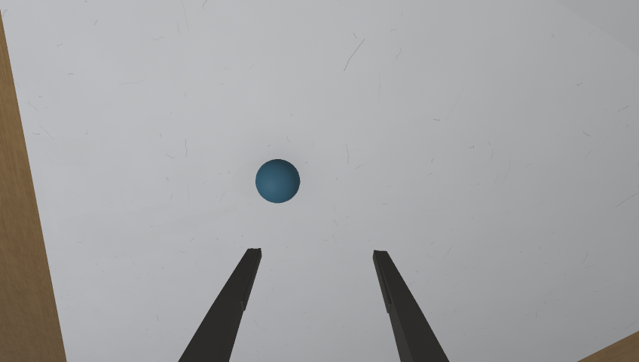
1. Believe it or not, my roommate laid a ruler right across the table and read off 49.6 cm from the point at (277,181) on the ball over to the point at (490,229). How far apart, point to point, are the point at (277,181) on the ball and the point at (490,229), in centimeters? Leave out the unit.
49.6
